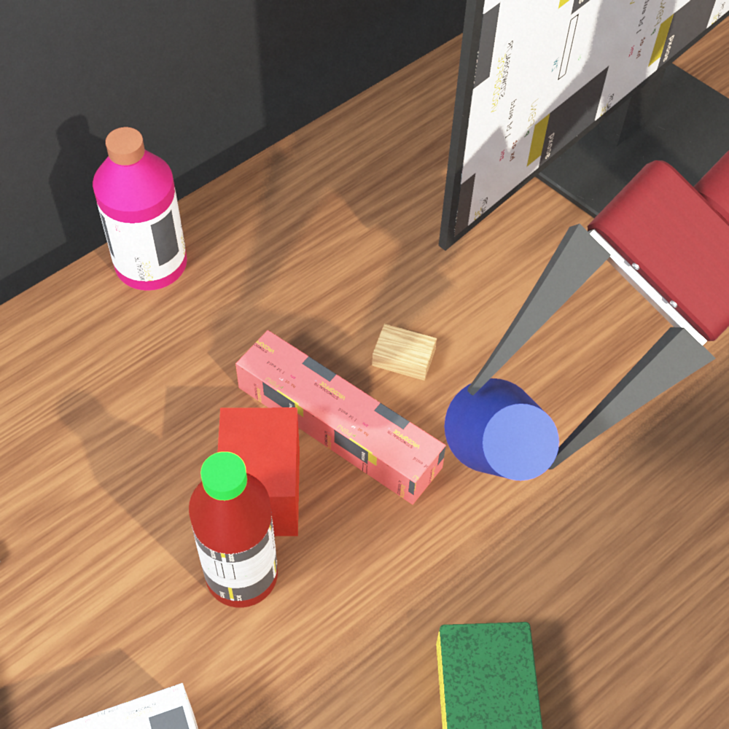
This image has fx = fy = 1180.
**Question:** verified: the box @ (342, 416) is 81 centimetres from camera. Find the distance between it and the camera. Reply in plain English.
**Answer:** You said it's 81 centimetres.

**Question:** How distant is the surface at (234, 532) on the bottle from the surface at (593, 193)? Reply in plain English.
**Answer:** 44.5 centimetres

